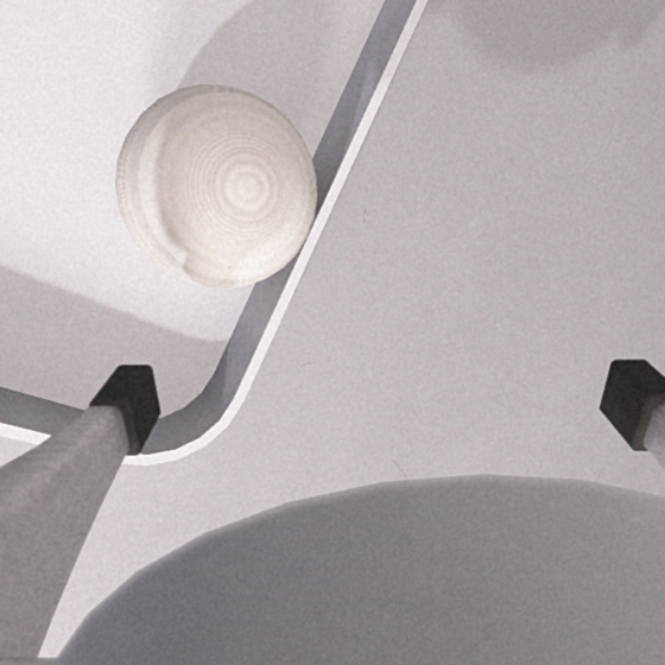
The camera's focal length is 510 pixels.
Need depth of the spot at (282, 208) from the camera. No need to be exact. about 0.13m
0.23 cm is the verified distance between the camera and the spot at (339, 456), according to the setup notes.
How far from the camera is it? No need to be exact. It looks closer to 0.23m, so I'd double-check that 0.23 cm.
